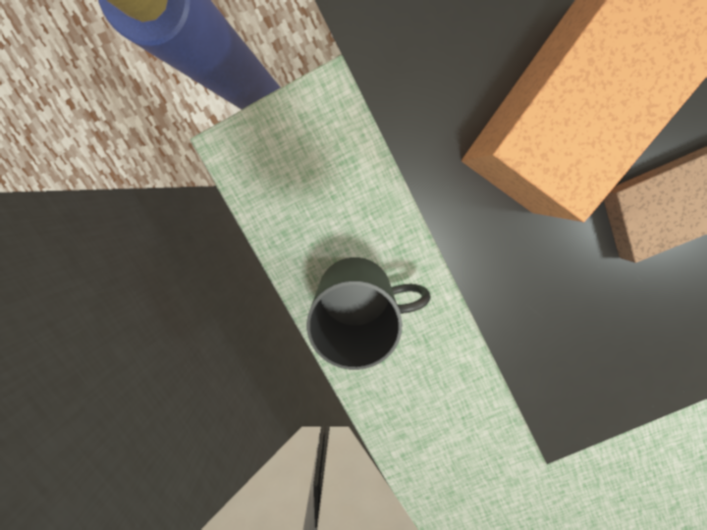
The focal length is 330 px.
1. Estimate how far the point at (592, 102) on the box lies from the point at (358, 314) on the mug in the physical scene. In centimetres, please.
About 30.4 centimetres
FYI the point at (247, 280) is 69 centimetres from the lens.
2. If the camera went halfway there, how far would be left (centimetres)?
34.5 centimetres
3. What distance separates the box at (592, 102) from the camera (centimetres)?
About 26.7 centimetres
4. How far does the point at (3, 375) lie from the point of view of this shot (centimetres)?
About 24.1 centimetres
